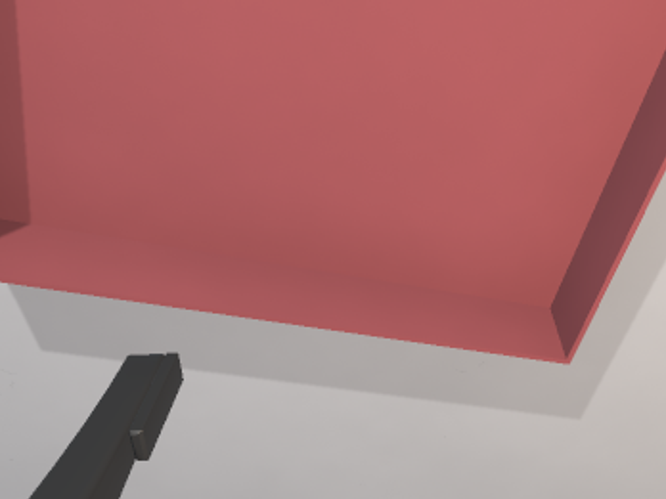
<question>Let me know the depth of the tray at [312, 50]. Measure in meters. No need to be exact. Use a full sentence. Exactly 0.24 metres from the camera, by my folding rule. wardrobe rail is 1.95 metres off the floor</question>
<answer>Measured from the camera, the tray at [312, 50] is 0.24 metres away.</answer>
